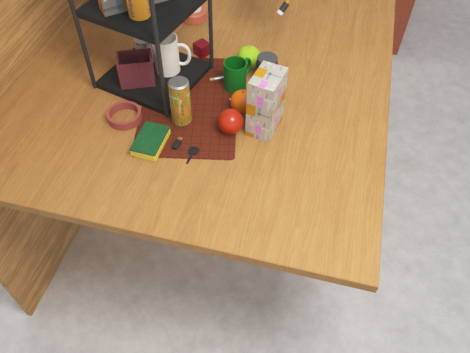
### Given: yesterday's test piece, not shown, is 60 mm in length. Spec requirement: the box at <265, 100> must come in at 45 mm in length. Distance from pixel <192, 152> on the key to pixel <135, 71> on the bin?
294 mm

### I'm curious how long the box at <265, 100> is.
198 mm

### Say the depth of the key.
1177 mm

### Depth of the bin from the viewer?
1267 mm

